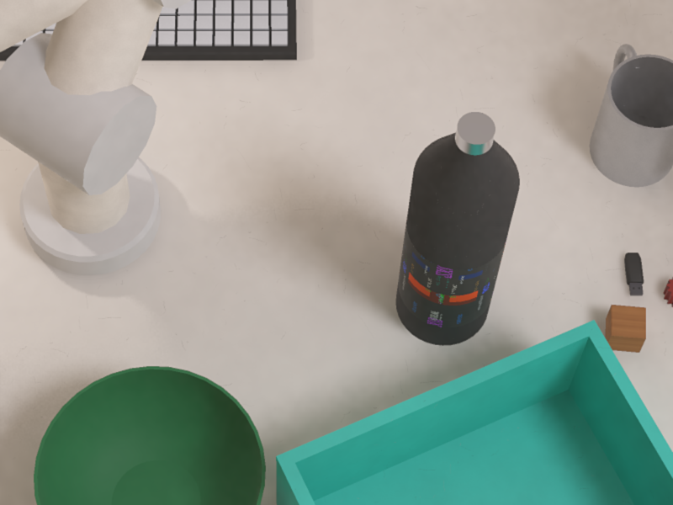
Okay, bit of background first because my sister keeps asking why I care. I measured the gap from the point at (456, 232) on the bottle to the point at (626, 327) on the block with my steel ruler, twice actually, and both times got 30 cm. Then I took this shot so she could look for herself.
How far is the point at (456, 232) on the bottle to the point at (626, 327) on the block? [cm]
30

